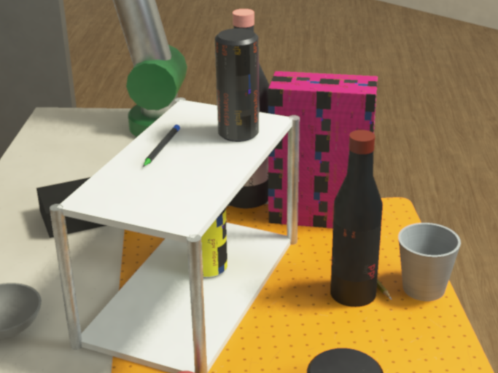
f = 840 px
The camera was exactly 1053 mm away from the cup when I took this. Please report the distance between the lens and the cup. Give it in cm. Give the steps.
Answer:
Depth = 105.3 cm (from the question)
There's nothing to calculate: the depth is 105.3 cm.
